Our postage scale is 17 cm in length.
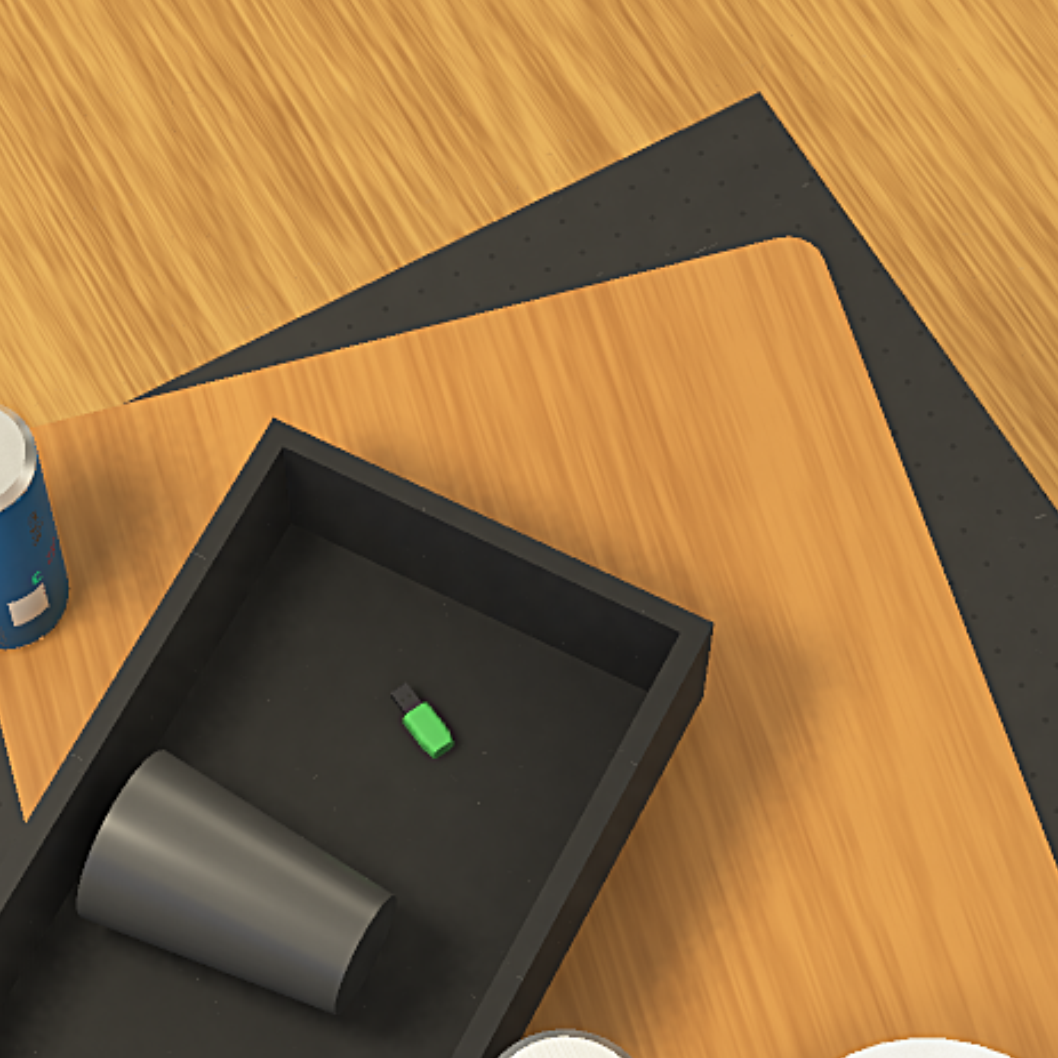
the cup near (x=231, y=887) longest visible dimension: 12 cm
